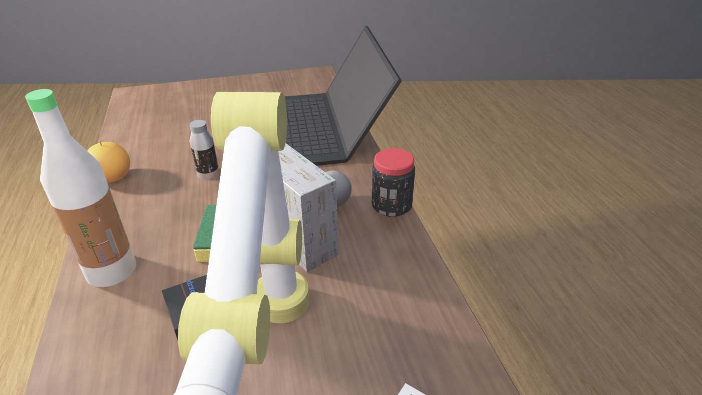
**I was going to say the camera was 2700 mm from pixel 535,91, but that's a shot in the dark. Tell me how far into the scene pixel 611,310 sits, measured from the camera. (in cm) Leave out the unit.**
185.9

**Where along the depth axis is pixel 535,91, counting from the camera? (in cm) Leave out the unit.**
334.4

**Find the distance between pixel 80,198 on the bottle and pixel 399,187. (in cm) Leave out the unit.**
48

